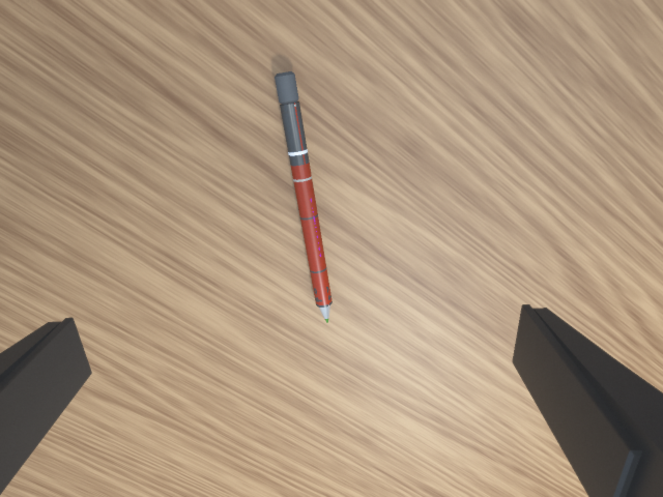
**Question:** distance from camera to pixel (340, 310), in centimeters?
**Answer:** Approximately 19.7 cm

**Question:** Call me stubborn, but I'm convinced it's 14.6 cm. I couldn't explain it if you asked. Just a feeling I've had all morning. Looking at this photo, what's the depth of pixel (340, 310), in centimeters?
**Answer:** Approximately 19.7 cm

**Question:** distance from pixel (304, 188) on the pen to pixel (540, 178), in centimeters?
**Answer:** Approximately 9.5 cm

